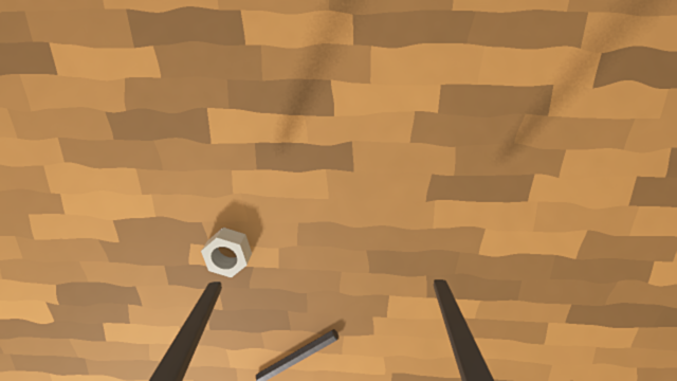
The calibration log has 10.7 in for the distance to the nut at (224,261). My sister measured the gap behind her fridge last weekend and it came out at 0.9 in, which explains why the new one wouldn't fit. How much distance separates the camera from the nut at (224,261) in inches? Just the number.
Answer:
10.7
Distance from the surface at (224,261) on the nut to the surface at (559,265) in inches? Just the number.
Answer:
8.2
